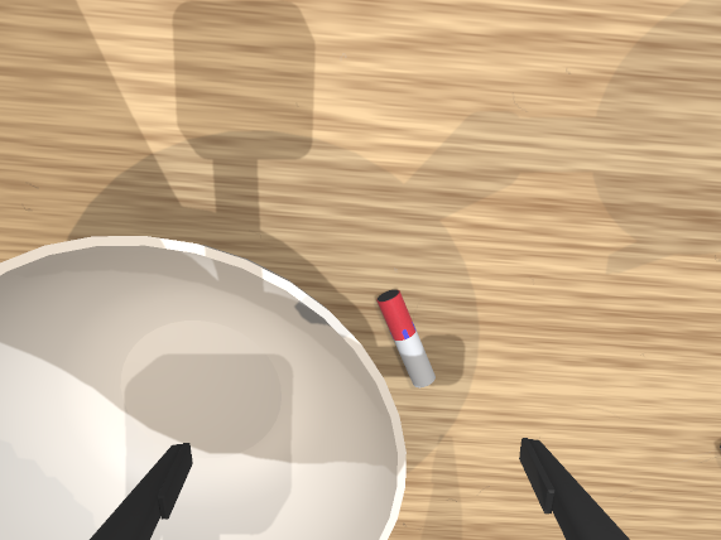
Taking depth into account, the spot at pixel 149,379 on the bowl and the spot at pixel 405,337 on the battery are 11.4cm apart.
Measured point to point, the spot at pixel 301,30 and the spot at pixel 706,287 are 19.5cm apart.
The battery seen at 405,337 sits 20.9cm from the camera.
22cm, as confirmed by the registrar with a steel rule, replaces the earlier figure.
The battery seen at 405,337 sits 22cm from the camera.
